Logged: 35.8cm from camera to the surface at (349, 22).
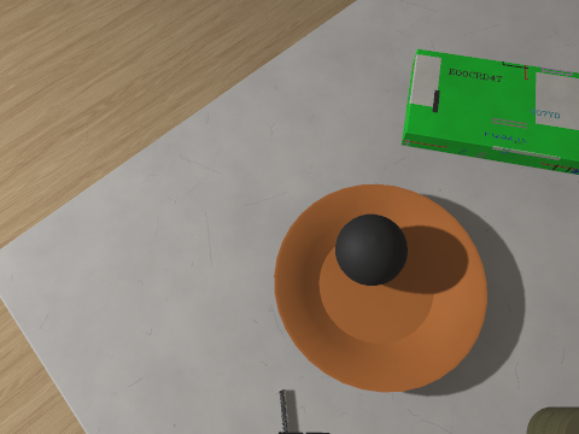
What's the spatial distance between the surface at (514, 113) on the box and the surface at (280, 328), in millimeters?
208
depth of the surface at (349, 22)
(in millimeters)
358
